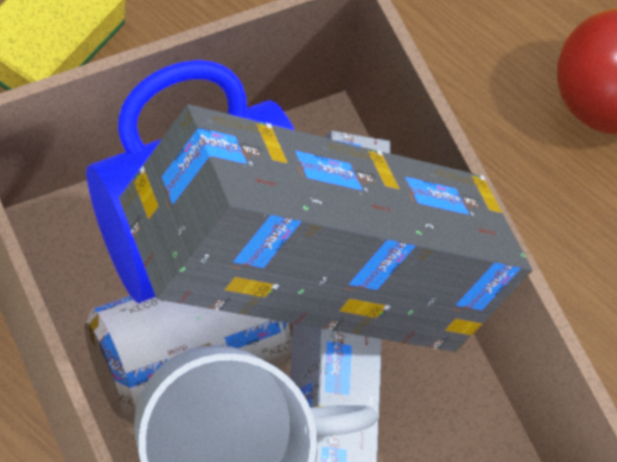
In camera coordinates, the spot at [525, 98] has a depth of 1302 mm.
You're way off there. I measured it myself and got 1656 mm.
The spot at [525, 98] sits 1656 mm from the camera.
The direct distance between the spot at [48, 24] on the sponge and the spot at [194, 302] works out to 409 mm.
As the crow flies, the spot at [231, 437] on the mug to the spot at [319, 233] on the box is 198 mm.
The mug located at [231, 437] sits 1390 mm from the camera.
